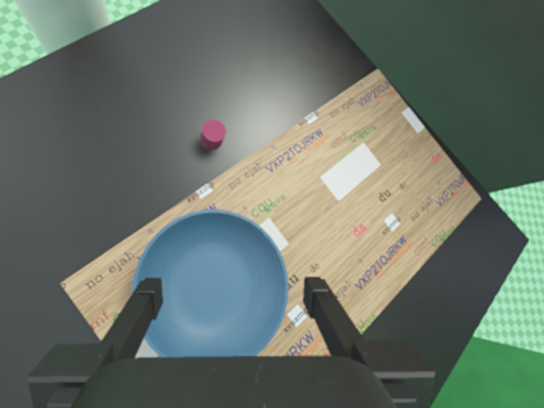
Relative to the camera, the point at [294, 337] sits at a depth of 10.4 inches.
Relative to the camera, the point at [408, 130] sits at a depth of 14.7 inches.
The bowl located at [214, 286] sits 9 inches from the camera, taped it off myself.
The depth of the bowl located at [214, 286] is 9 inches.
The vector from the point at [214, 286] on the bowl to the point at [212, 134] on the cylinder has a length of 5.4 inches.
